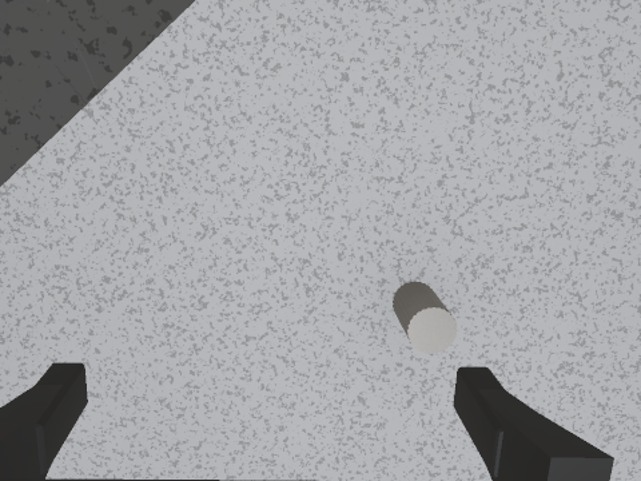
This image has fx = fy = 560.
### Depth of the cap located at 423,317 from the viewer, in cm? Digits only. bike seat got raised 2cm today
19

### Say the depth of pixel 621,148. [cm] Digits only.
20

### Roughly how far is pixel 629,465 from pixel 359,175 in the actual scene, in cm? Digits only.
16

